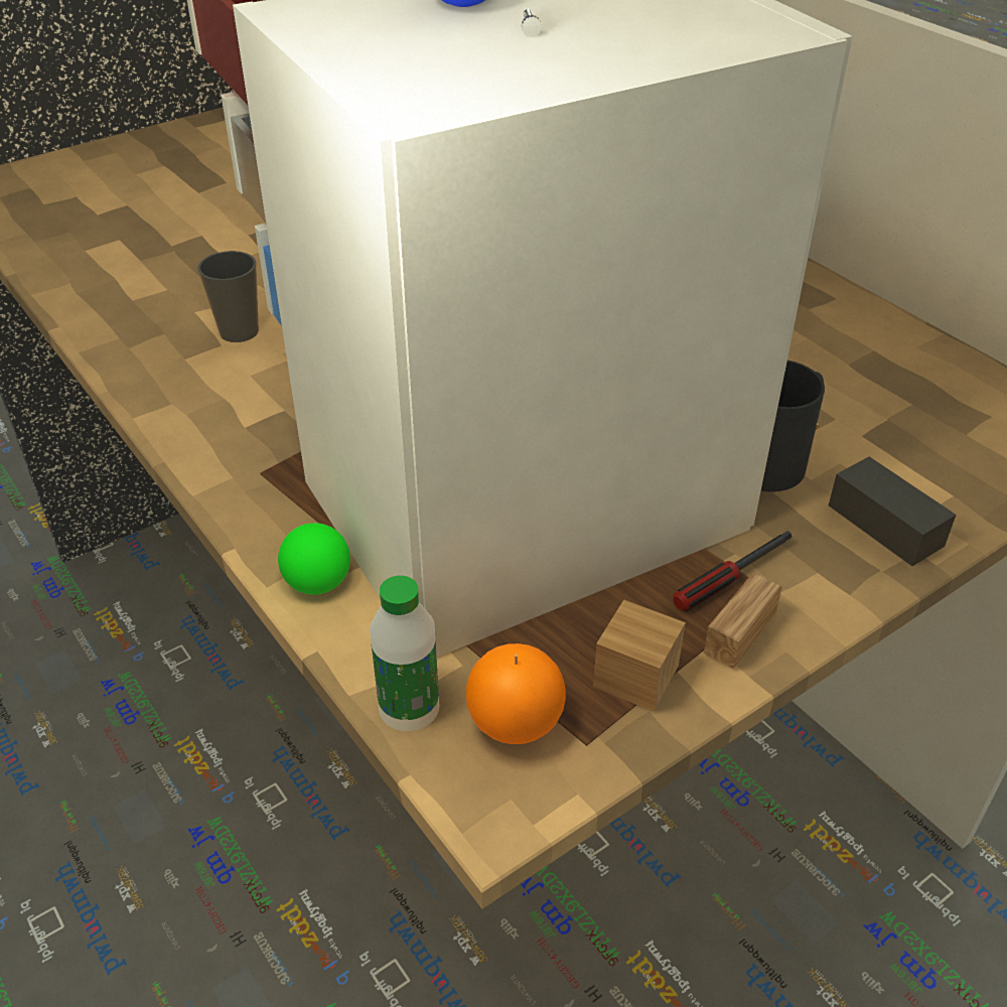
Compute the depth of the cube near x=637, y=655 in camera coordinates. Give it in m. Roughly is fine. 0.93 m
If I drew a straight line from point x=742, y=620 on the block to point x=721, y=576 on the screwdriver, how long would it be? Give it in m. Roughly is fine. 0.08 m
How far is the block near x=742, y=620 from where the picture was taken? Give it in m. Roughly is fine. 0.99 m
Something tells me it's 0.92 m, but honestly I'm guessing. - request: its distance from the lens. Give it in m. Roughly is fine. 0.99 m
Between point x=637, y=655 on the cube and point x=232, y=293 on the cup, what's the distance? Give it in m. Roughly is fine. 0.69 m
